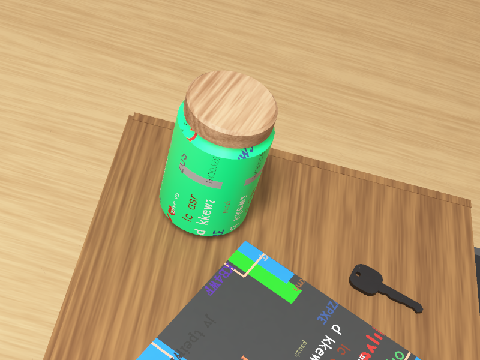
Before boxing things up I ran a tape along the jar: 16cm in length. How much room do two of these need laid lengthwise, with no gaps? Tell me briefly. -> Going by the figure you gave, it's 32cm.
